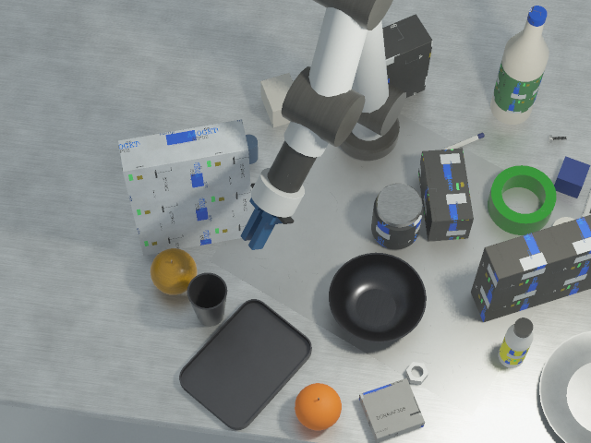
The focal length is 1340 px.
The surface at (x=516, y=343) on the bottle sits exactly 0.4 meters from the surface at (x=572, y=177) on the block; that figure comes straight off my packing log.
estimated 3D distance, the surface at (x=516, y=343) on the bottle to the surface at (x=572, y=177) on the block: 0.4 meters.
